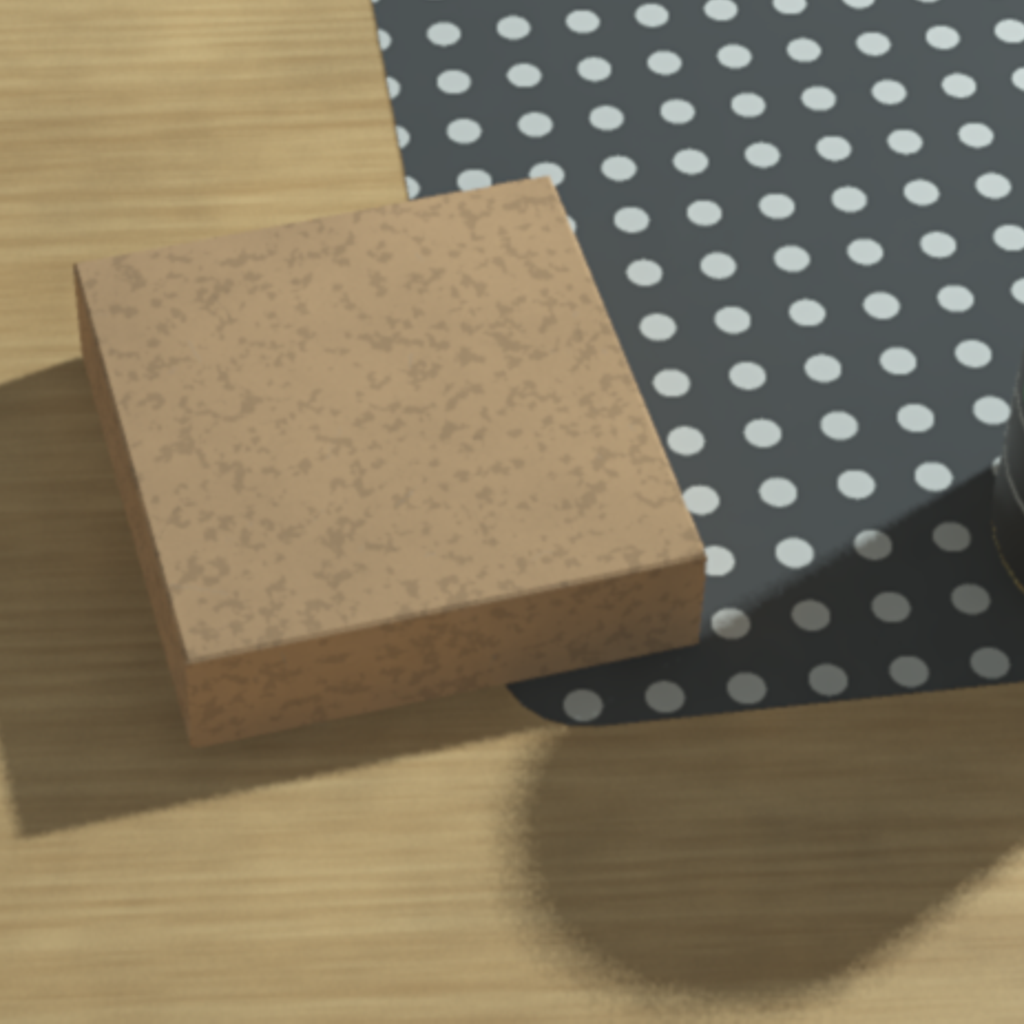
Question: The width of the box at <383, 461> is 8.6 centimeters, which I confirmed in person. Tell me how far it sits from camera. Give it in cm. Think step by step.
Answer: Actual size ~ 8.6 cm (given)
Edge pixels: (125, 508), (641, 400)
Size in pixels = sqrt((641 - 125)**2 + (508 - 400)**2) = 527 px
Focal length ~ 3520 px
Depth = focal length * actual size / size in pixels = 3520 * 8.6 / 527 = 57.4 cm
